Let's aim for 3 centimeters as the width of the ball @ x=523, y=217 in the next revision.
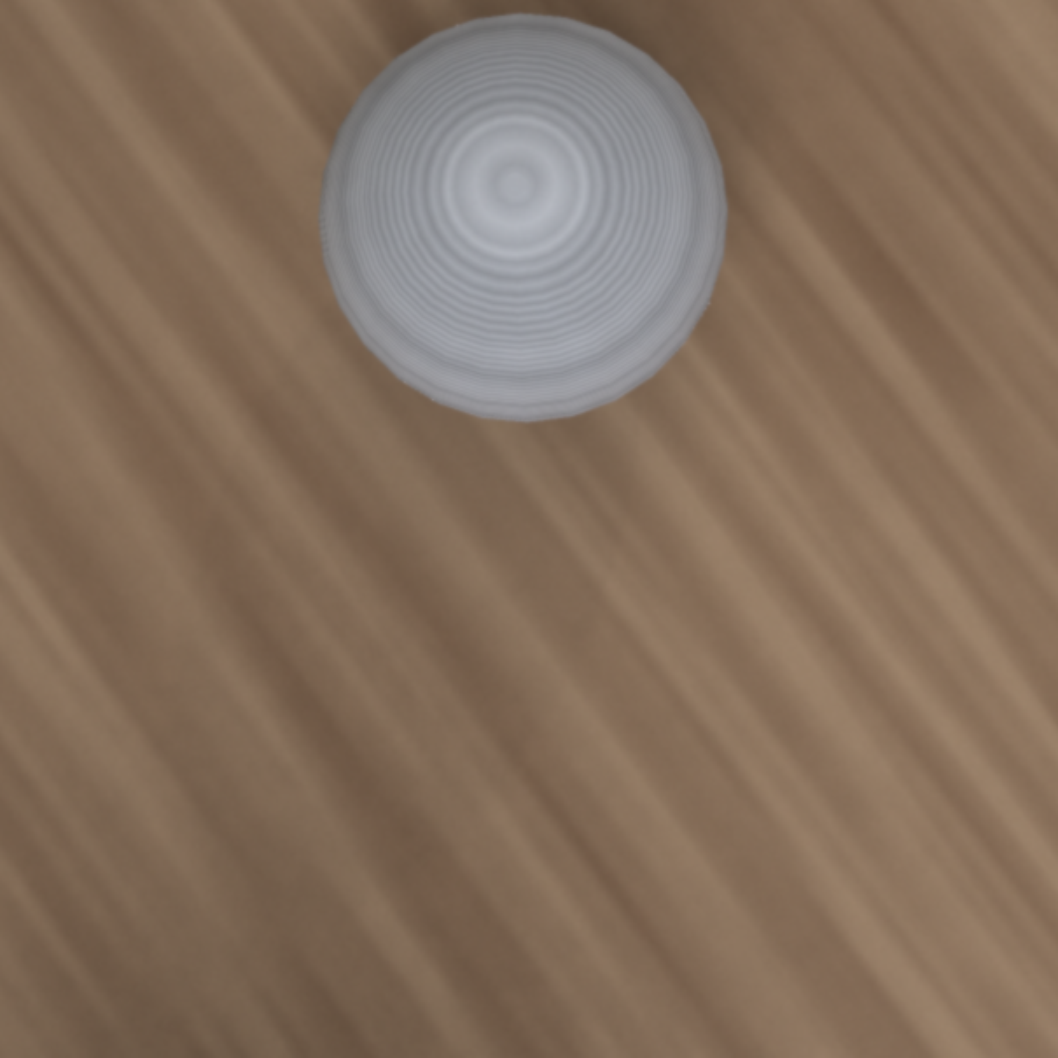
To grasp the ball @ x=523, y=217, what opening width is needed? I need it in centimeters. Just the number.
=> 4
